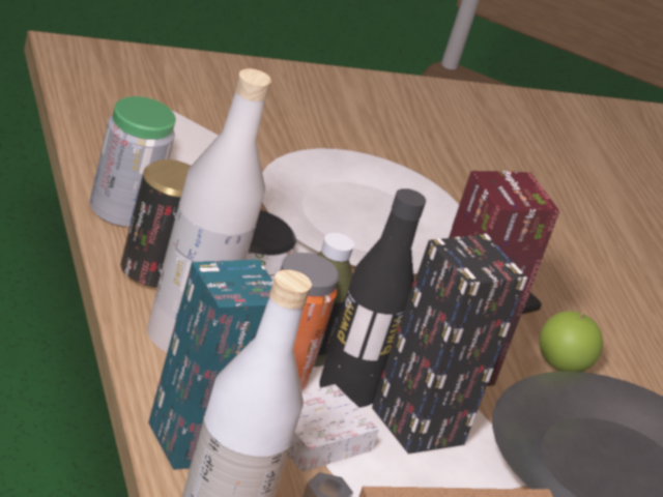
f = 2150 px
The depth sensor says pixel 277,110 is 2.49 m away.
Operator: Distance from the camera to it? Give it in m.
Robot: 2.49 m.
